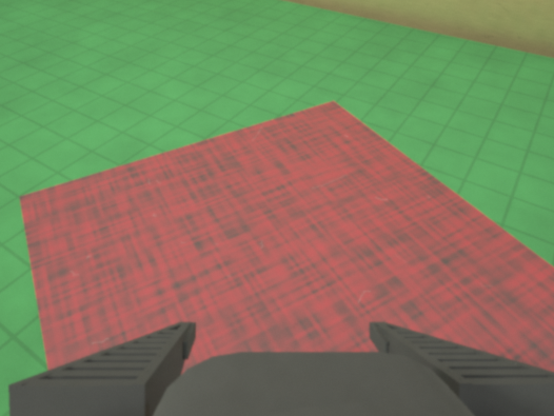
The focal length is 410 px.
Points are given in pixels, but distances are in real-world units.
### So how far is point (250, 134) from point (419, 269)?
17.8 centimetres

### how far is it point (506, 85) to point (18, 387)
46.9 centimetres

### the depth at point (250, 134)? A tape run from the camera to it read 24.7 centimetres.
24.7 centimetres

